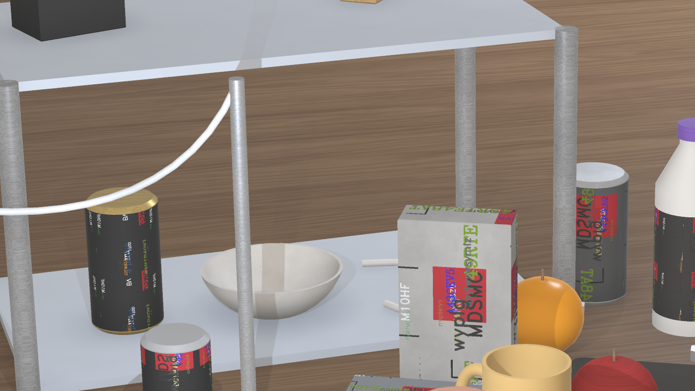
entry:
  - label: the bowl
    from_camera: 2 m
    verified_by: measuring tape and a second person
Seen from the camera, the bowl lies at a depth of 2 m.
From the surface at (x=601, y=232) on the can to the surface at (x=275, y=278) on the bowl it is 0.3 m.
